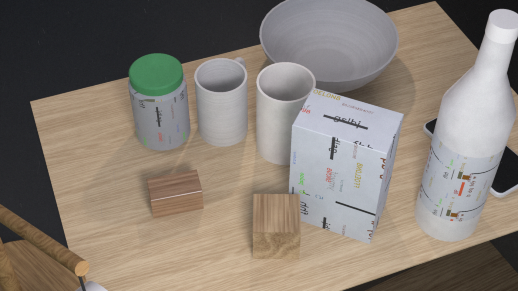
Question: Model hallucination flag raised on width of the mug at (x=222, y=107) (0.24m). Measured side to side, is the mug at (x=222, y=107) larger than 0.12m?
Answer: no

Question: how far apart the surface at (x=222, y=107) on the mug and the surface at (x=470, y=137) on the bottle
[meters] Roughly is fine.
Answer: about 0.32m

